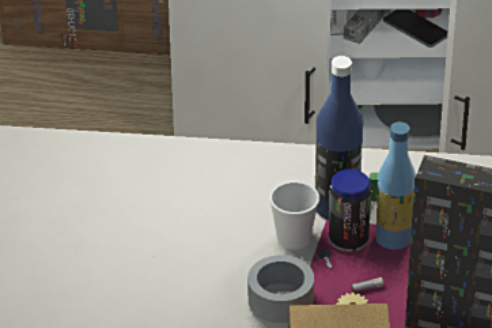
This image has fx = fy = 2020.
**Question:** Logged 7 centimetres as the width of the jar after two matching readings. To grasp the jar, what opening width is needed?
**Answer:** 7 centimetres

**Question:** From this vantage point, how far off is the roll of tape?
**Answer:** approximately 345 centimetres

